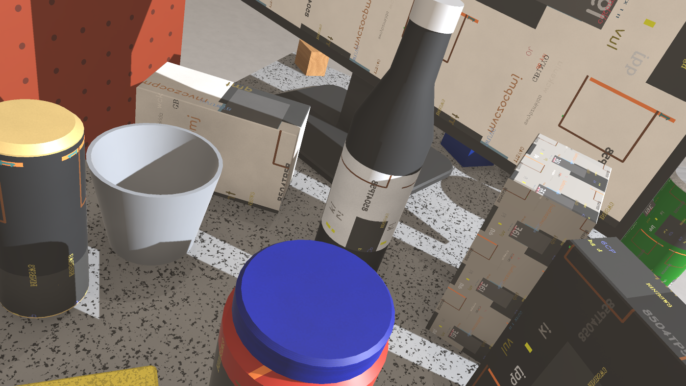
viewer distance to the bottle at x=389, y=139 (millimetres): 347
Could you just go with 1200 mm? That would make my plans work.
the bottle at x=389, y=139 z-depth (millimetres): 347
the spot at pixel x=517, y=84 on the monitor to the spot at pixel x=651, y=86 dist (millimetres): 105
